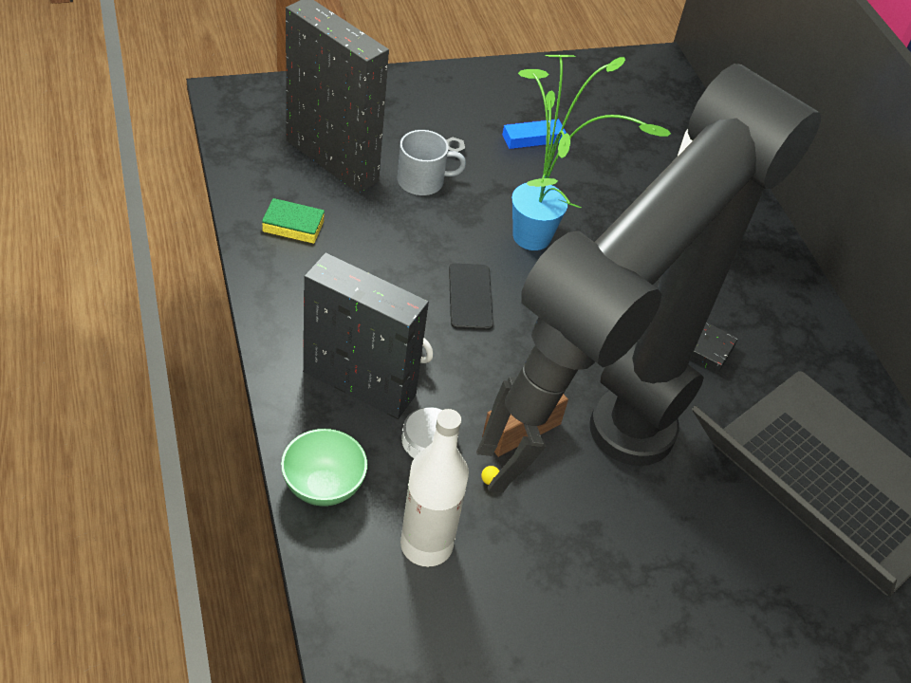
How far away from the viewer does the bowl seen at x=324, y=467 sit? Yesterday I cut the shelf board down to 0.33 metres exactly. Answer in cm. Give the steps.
Physical size ≈ 11.5 cm
Opposite edges: (295, 494), (351, 438)
Size in the image = √((351 - 295)² + (494 - 438)²) = 79 px
Focal length ≈ 1130 px
Distance = focal length × physical size / size in the image = 1130 × 11.5 / 79 = 164.5 cm
